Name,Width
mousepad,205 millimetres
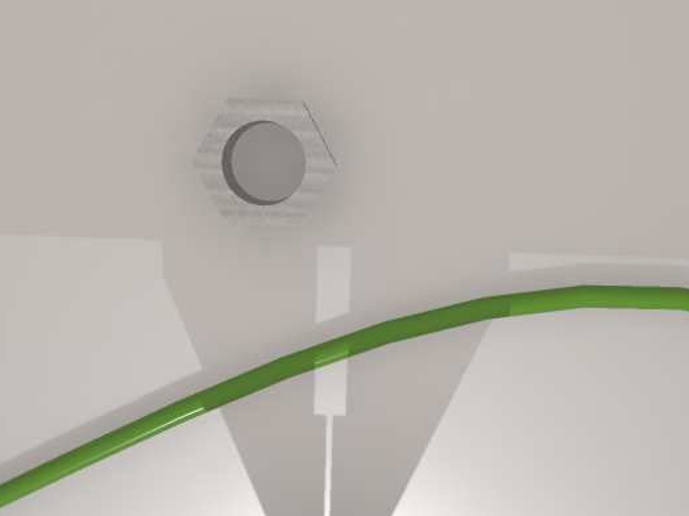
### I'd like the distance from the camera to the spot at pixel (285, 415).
Approximately 131 millimetres.

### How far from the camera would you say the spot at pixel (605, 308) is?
The spot at pixel (605, 308) sits about 129 millimetres away.

